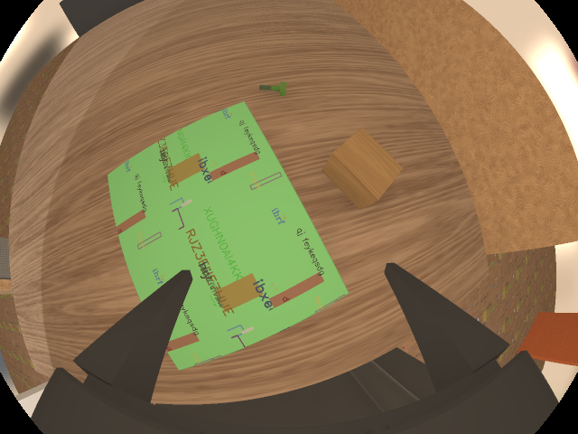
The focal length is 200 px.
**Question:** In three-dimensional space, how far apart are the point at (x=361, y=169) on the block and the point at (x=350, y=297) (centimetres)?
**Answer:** 12.7

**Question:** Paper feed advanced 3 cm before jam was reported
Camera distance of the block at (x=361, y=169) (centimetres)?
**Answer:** 17.5

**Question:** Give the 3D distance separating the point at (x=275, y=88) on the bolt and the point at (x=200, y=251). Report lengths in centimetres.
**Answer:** 21

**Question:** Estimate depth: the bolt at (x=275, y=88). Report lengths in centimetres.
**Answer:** 22

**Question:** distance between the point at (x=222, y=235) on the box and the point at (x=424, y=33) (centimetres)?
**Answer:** 60.4

